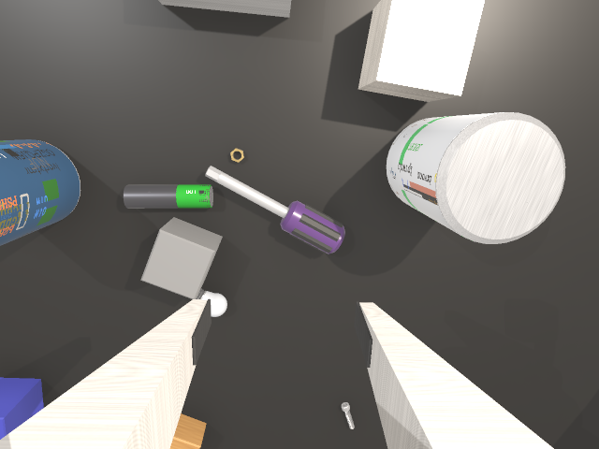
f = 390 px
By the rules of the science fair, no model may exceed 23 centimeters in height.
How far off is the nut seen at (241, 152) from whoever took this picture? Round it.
30 centimeters

